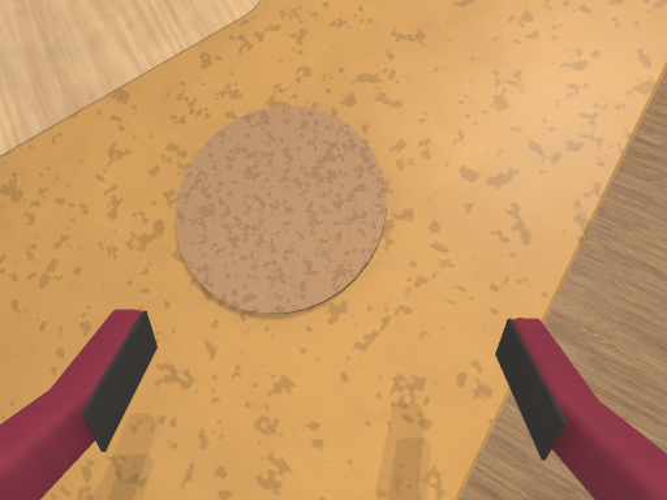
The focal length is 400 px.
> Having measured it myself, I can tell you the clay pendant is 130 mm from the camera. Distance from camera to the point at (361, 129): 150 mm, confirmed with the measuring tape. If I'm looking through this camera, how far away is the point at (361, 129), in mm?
That's 150 mm.
